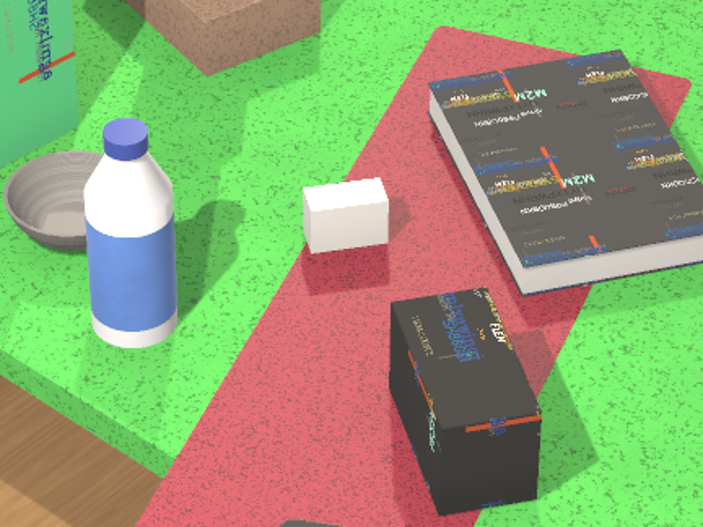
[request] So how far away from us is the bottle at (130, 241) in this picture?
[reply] 216 cm
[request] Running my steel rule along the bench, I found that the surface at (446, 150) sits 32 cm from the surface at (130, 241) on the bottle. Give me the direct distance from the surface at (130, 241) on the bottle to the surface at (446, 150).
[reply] 32 cm
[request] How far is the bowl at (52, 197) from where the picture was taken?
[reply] 230 cm
